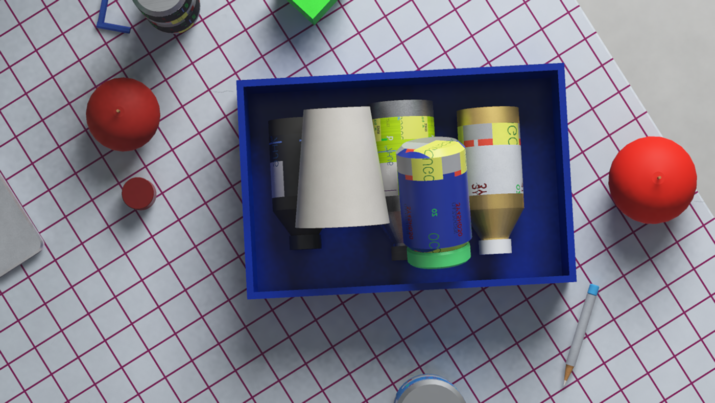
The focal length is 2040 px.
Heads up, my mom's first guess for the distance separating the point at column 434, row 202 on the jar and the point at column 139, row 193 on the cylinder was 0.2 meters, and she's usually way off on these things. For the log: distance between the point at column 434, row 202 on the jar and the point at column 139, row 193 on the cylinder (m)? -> 0.3
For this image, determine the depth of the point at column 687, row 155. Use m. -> 1.9
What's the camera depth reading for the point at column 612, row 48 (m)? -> 2.7
